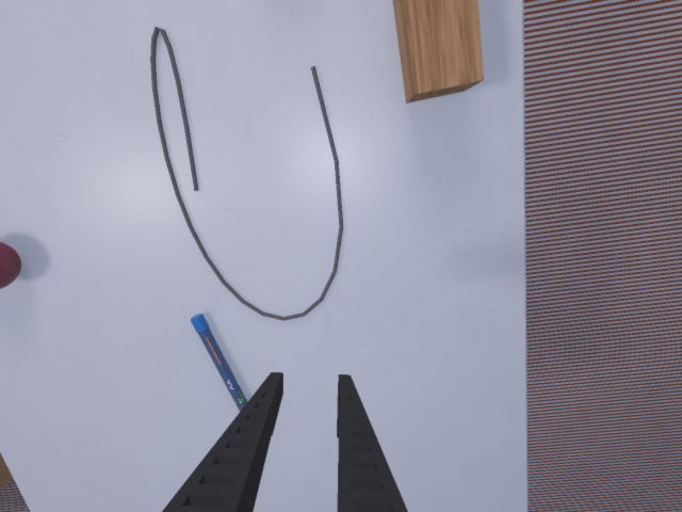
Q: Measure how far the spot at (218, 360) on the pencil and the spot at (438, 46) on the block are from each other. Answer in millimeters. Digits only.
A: 275
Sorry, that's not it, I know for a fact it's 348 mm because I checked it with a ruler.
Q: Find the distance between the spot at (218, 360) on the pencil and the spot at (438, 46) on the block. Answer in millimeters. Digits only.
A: 348
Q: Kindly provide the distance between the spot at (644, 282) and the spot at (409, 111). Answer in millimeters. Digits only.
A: 1455
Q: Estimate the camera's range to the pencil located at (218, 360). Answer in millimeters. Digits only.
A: 376
